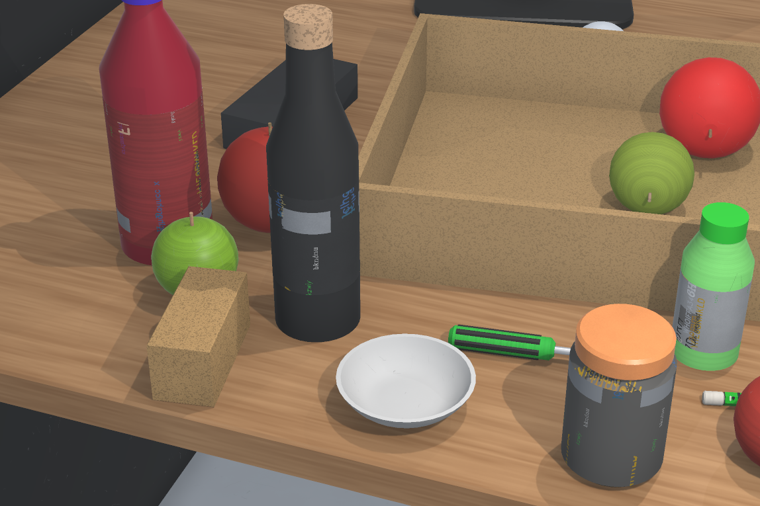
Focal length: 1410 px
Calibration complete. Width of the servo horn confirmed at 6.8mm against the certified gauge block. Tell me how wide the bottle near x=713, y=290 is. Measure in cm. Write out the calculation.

Depth ≈ 92.4 cm
Opposite edges: (678, 281), (750, 291)
Apparent span = sqrt((750 - 678)^2 + (291 - 281)^2) = 73 px
Physical span = depth * apparent span / focal length = 92.4 * 73 / 1410 = 4.8 cm
